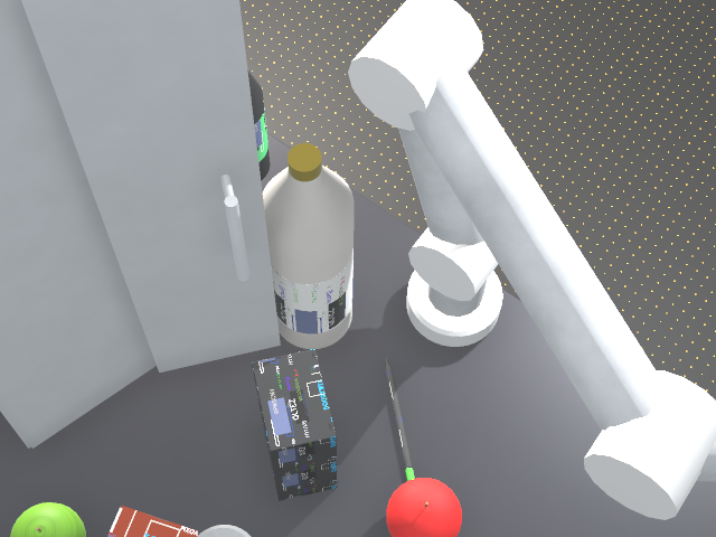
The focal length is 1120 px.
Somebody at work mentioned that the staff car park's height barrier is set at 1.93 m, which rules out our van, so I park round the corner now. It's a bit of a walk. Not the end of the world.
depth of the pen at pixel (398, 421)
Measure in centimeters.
118.5 centimetres

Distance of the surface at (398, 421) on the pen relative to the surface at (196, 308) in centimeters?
25 centimetres

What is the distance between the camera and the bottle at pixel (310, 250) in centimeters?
103.4 centimetres

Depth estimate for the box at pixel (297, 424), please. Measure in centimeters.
102.6 centimetres

